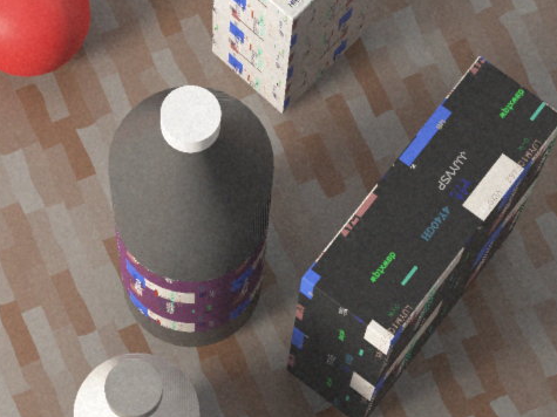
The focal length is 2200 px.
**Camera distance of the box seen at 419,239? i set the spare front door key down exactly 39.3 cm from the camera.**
The box seen at 419,239 sits about 117.3 cm away.

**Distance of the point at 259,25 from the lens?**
Approximately 131.9 cm.

